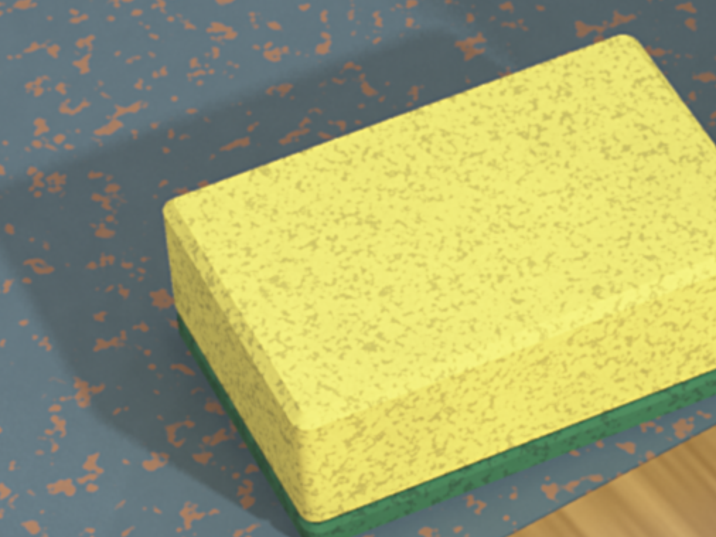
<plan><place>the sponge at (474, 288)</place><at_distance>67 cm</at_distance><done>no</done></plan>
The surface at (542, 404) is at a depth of 80.4 cm.
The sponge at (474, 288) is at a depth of 79.9 cm.
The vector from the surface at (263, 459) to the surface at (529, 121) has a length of 7.6 cm.
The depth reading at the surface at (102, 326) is 84.4 cm.
